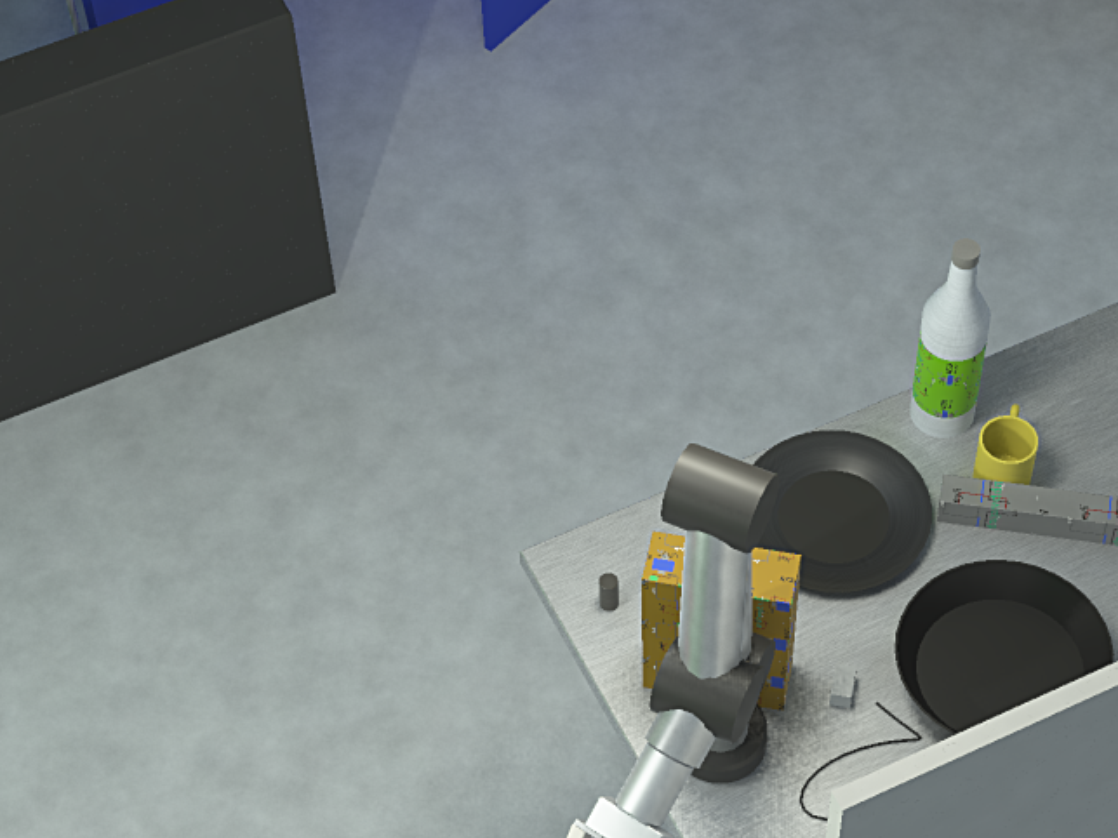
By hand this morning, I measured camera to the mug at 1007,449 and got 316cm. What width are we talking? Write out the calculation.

Depth = 316.0 cm (as stated)
Edge pixels: (979, 438), (1035, 448)
Size in the image = sqrt((1035 - 979)^2 + (448 - 438)^2) = 57 px
Focal length ≈ 2740 px
True size = depth * size in the image / focal length = 316.0 * 57 / 2740 = 6.6 cm
